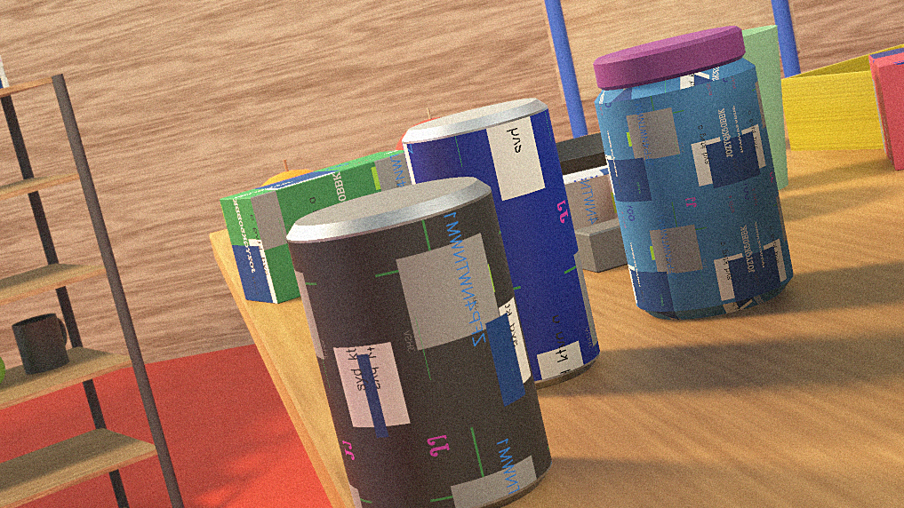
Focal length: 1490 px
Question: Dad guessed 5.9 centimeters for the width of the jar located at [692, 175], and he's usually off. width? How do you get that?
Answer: Distance ≈ 70.9 cm
Edges: (614, 192), (772, 160)
Apparent span = √((772 − 614)² + (192 − 160)²) = 161 px
Real span = distance × apparent span ÷ focal length = 70.9 × 161 ÷ 1490 = 7.7 cm
